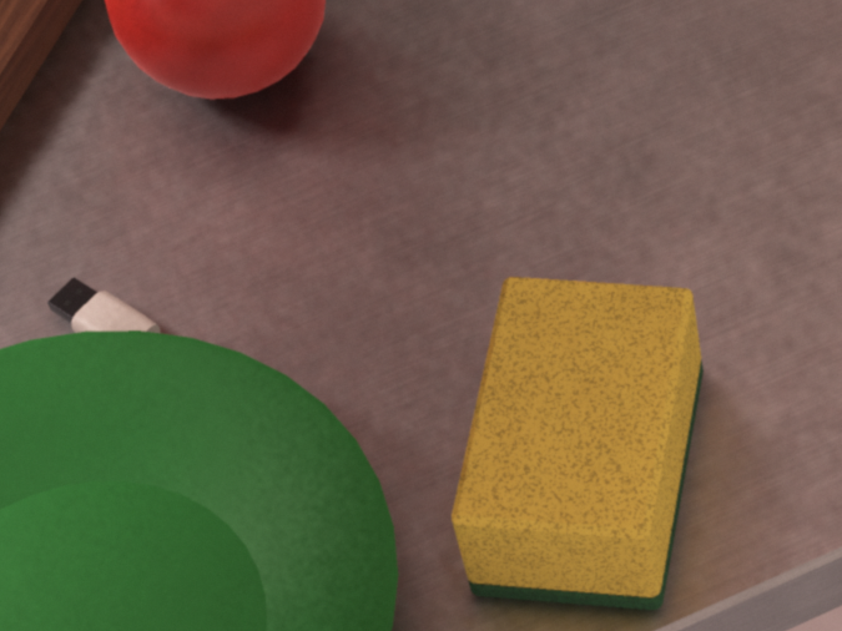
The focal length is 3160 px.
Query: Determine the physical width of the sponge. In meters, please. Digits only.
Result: 0.064
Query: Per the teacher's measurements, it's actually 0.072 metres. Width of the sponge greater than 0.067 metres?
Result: Yes.
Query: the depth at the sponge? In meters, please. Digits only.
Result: 1.002
